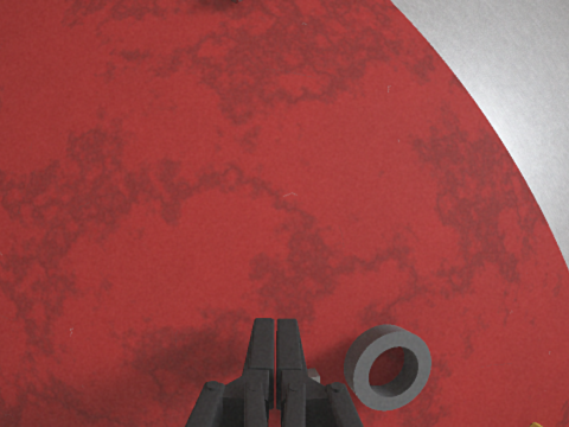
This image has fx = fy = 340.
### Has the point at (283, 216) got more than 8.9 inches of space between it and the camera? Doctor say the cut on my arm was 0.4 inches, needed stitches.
no

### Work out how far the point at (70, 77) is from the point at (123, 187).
approx 3.5 inches

